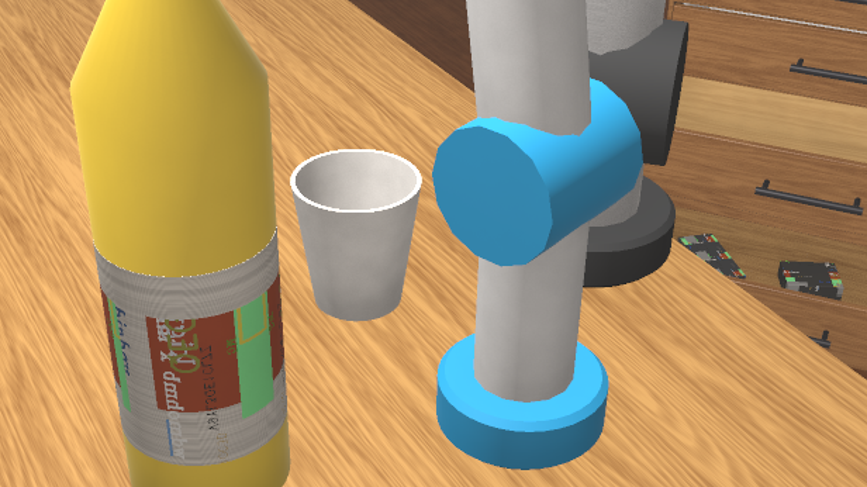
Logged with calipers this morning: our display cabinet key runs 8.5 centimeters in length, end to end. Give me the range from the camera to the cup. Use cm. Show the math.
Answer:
Actual size ≈ 11.1 cm
Edges: (356, 149), (356, 320)
Size in pixels = 320 − 149 = 171 px
Focal length ≈ 1290 px
Distance = focal length × actual size / size in pixels = 1290 × 11.1 / 171 = 83.7 cm
